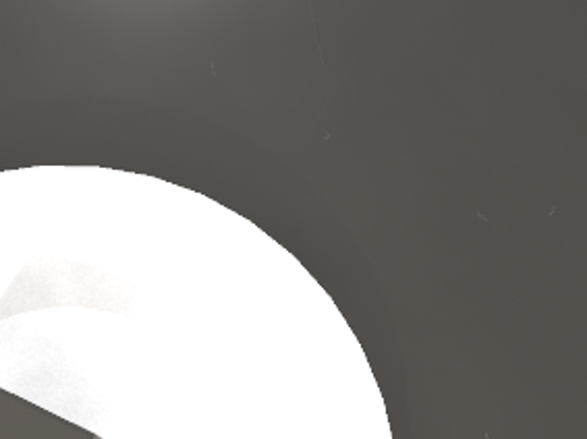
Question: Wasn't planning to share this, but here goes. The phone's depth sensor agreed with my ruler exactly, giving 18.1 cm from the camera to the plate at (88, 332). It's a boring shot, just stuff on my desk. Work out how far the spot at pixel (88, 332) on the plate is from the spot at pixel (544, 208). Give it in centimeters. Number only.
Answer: 11.3

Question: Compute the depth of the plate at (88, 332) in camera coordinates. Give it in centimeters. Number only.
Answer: 18.1

